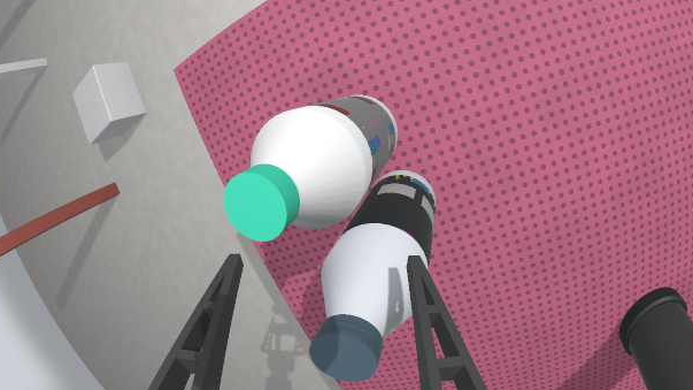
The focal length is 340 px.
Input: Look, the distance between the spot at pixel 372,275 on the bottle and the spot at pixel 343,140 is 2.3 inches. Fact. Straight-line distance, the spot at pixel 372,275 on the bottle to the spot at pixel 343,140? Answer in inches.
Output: 2.3
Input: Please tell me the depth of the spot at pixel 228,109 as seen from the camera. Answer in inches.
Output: 11.1
